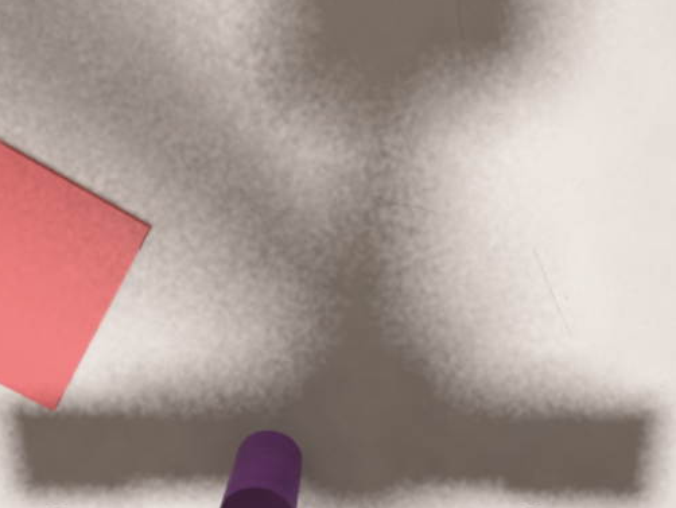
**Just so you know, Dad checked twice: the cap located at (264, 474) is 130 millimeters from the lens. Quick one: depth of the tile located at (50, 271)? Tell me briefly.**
Measured from the camera, the tile located at (50, 271) is 135 millimeters away.

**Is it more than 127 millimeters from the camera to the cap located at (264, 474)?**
yes

